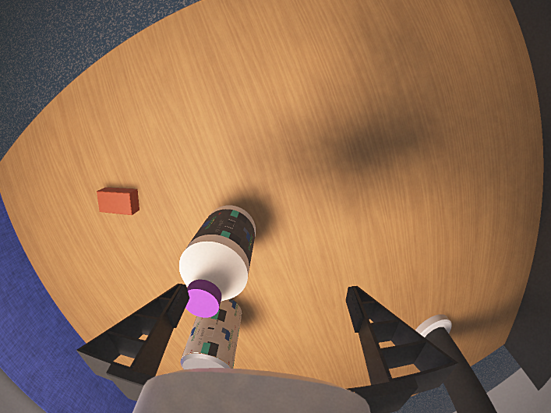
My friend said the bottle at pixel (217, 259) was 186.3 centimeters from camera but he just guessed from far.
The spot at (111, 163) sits 28.6 centimeters from the camera.
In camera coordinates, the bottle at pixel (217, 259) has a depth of 19.9 centimeters.
